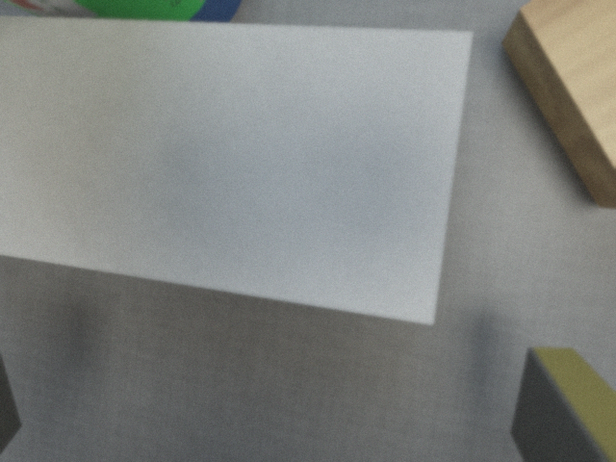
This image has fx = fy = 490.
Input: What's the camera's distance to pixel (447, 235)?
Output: 12 centimetres
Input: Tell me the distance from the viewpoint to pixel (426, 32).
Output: 8 centimetres
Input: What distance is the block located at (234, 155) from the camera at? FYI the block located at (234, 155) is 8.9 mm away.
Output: I think there's been a mix-up: it looks like 8.9 centimetres, not 8.9 mm.
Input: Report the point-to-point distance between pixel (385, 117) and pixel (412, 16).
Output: 4.9 centimetres
